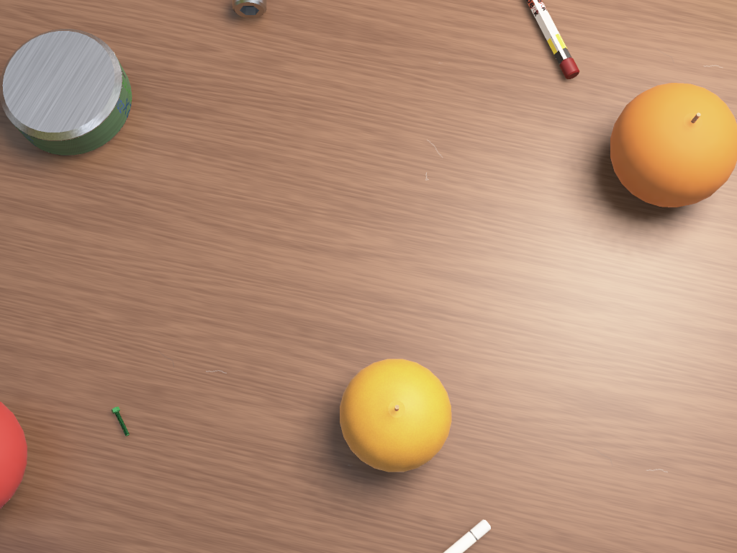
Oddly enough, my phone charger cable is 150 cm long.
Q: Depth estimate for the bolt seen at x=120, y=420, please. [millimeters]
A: The depth of the bolt seen at x=120, y=420 is 591mm.
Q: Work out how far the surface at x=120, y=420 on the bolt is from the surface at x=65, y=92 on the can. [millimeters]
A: The distance from the surface at x=120, y=420 on the bolt to the surface at x=65, y=92 on the can is 226mm.
